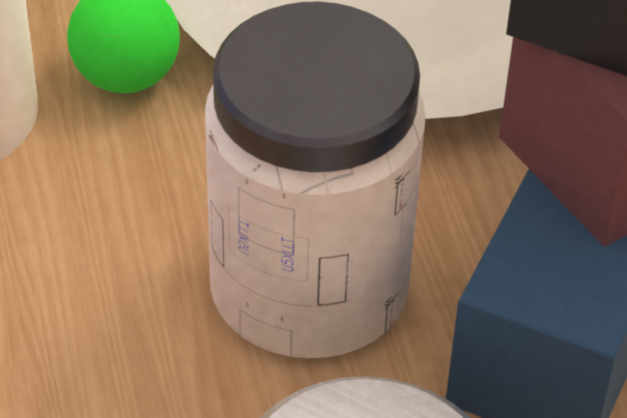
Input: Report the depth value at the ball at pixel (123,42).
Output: 69.6 centimetres.
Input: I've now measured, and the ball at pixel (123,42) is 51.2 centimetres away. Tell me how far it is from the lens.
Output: 51.2 centimetres.
